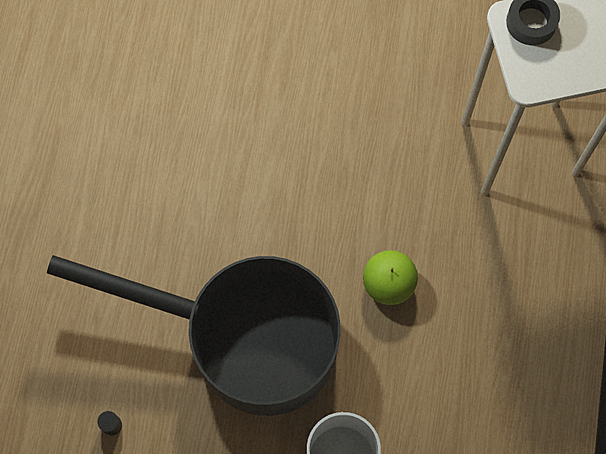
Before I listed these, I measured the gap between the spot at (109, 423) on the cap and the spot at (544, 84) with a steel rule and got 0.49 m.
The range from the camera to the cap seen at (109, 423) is 1.12 m.
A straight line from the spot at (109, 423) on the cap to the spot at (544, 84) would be 0.49 m long.
